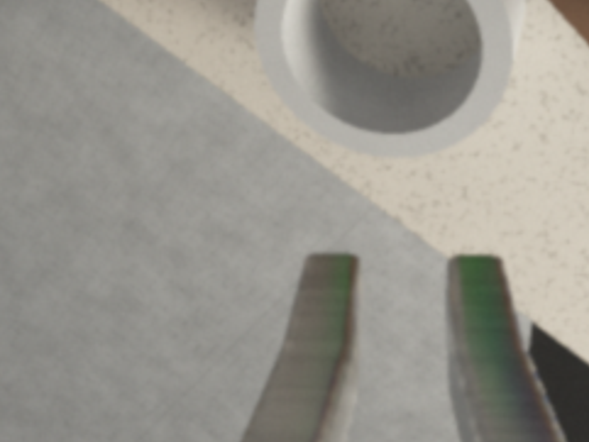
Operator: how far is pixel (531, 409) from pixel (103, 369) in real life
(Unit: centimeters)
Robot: 195.1 cm
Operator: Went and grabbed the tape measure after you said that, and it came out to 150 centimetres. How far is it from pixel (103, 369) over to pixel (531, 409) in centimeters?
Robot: 150 cm
